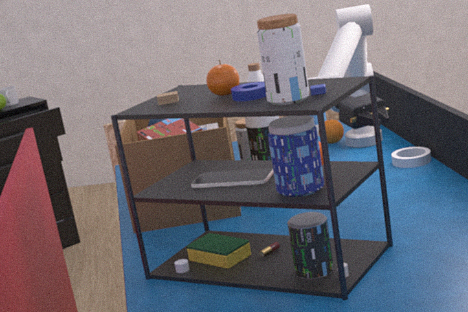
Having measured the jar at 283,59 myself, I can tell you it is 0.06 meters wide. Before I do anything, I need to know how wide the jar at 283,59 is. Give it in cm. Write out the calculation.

Real span ≈ 6.0 cm (given)
Answer: 6.0 cm
